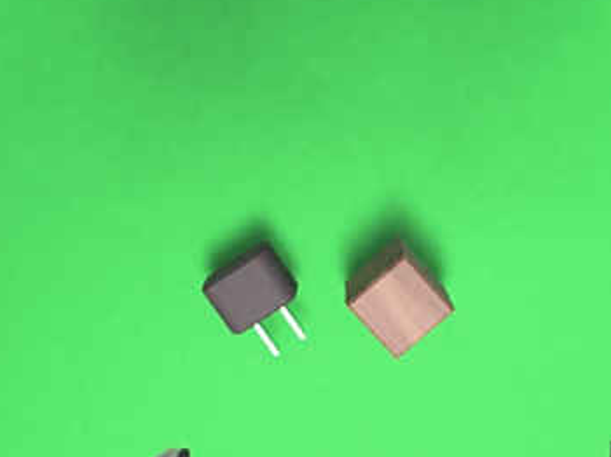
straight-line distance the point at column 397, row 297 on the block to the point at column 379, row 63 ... 9.2 centimetres
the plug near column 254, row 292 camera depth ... 29.8 centimetres
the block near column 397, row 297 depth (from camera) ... 28.7 centimetres
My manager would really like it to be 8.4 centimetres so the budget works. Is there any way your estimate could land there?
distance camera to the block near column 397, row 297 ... 28.7 centimetres
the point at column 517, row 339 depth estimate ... 32 centimetres
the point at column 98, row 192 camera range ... 31.3 centimetres
